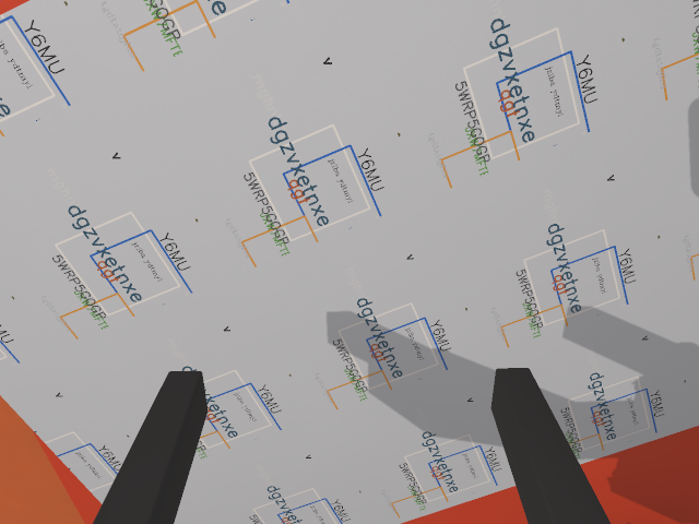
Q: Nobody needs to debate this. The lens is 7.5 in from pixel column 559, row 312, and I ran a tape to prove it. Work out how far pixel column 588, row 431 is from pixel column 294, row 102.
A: I get 6.2 in.
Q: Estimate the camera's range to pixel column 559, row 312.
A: It's 7.5 in away.
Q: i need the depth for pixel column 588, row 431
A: The camera is 8.5 in from pixel column 588, row 431.
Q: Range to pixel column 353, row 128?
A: Depth: 6.2 in.
